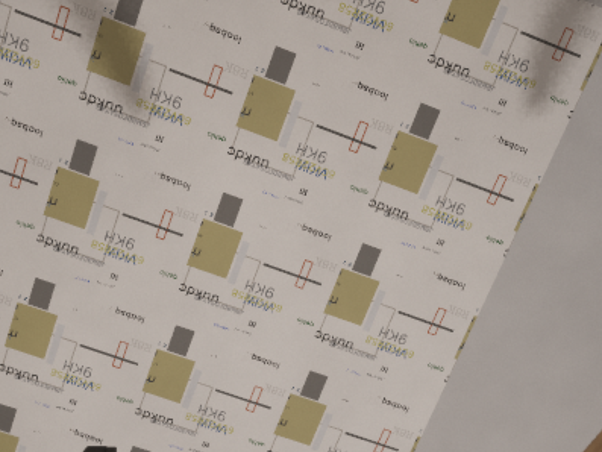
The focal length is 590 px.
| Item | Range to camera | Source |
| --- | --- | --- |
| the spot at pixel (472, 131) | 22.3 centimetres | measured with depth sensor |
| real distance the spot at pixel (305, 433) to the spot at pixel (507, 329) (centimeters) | 9.4 |
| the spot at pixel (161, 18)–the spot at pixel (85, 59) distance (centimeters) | 3.2 |
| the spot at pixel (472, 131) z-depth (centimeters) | 22.3 |
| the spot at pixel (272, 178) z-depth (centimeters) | 22.4 |
